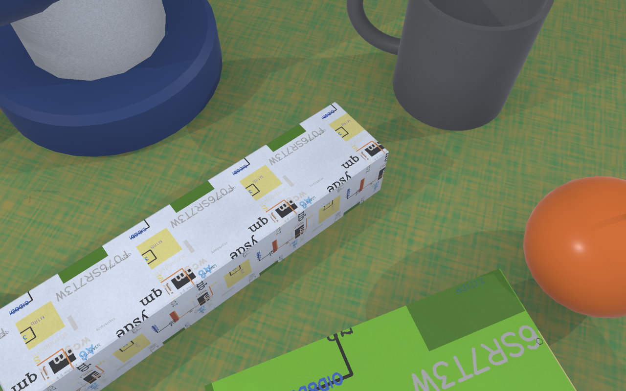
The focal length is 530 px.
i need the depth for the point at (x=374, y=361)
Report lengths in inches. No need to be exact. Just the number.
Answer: 8
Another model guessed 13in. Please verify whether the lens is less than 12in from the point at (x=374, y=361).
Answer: yep
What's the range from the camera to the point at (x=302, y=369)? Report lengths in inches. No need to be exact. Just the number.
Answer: 8
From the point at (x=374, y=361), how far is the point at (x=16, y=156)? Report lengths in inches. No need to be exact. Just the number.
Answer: 9
